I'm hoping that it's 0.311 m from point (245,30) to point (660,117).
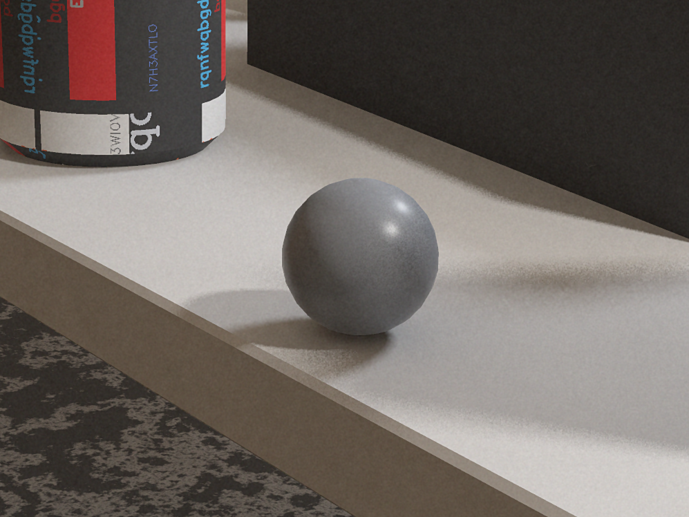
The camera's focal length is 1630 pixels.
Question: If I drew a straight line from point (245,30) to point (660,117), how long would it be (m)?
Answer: 0.35

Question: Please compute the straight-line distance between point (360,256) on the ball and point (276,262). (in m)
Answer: 0.08

